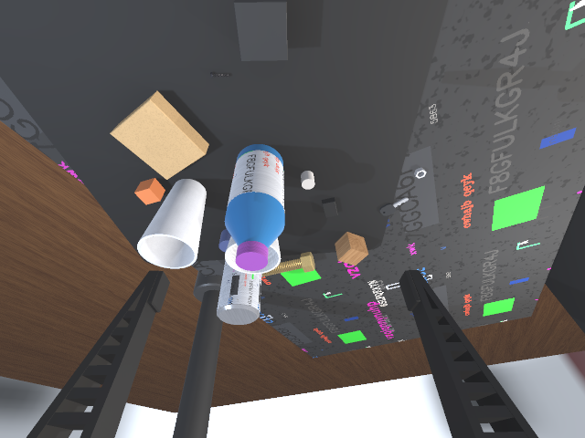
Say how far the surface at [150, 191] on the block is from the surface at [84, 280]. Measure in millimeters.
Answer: 1952
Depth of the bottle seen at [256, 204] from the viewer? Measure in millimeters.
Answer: 262
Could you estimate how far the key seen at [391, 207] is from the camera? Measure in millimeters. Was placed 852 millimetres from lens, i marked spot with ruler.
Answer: 852
